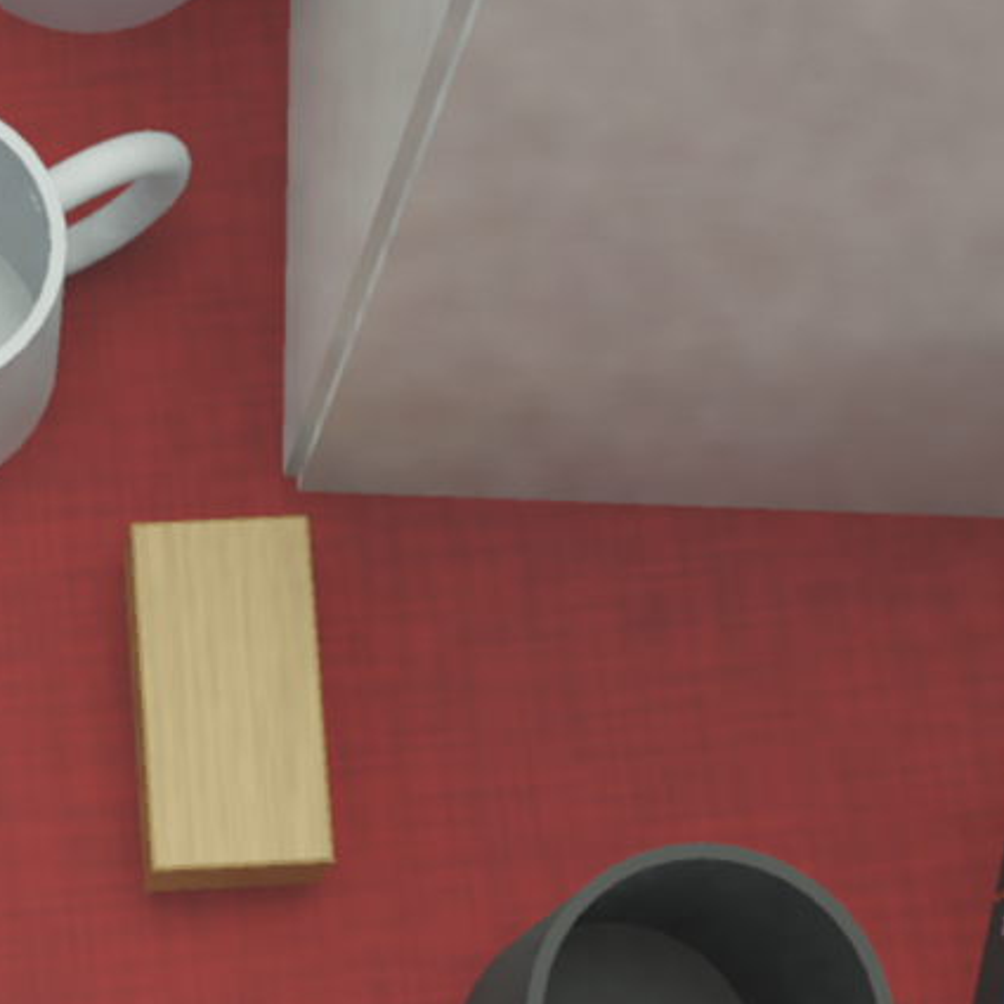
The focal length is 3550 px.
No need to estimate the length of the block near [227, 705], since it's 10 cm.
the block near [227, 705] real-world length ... 10 cm
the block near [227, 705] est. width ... 5.1 cm
